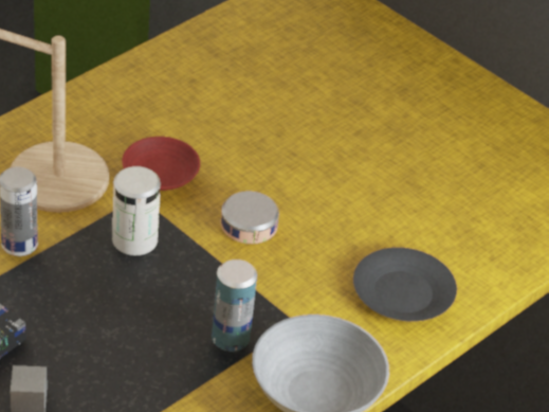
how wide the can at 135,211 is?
0.06m

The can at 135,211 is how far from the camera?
2.36m

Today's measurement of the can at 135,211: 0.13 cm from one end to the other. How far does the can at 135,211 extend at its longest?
I think there's been a mix-up: it looks like 0.13m, not 0.13 cm.

